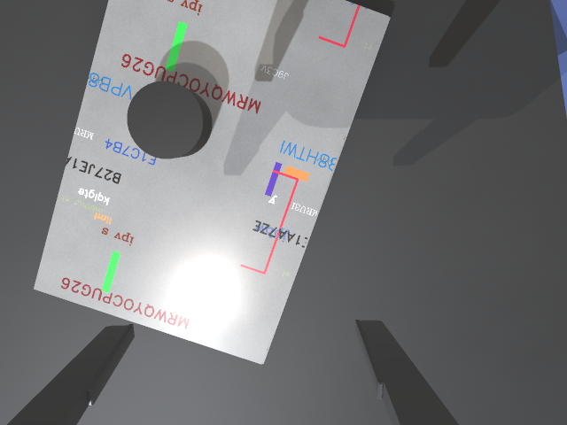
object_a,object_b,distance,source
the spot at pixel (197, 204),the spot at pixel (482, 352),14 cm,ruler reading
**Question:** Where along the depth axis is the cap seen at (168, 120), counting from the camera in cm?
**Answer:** Around 15.2 cm

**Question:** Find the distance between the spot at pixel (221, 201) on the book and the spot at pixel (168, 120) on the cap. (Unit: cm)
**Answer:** Around 3.9 cm

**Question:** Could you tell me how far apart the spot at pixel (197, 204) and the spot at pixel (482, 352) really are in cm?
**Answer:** 14 cm

